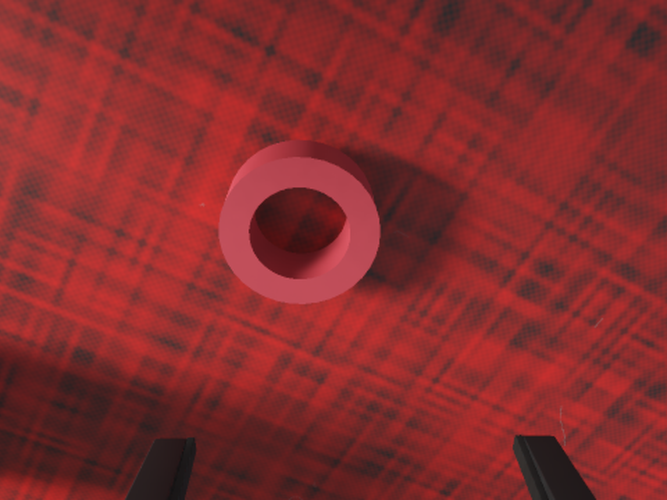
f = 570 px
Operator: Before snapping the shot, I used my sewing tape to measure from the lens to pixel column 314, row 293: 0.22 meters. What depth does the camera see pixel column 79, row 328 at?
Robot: About 0.25 meters.
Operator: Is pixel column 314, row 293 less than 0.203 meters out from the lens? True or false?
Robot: False.
